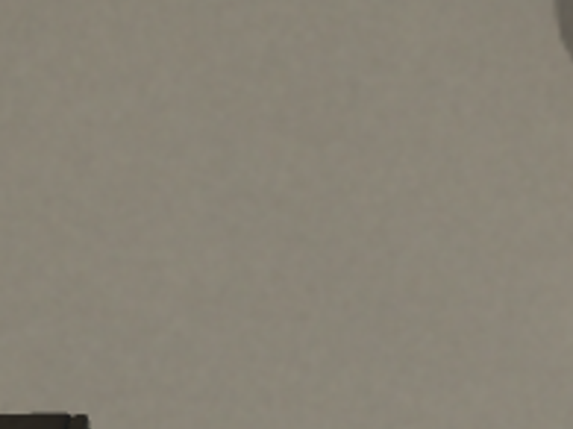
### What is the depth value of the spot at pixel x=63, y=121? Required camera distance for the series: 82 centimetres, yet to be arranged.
Around 31.4 centimetres.

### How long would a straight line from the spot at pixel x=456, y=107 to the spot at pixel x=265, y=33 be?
Around 4.1 centimetres.

